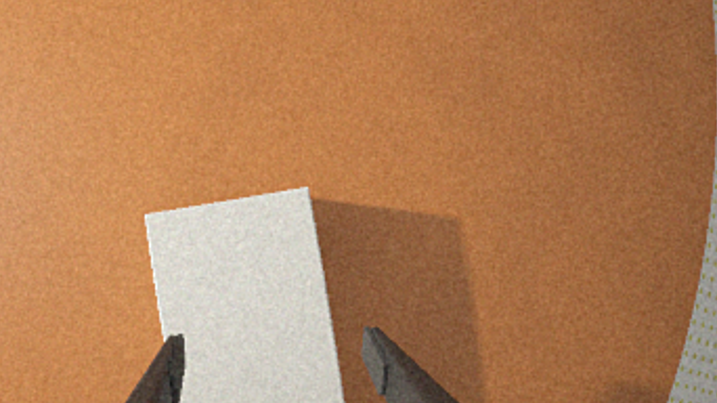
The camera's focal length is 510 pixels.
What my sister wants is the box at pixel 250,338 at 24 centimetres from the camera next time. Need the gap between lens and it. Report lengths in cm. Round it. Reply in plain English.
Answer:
The box at pixel 250,338 sits about 19 centimetres away.
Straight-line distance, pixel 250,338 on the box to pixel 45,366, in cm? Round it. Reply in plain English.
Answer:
About 11 centimetres apart.
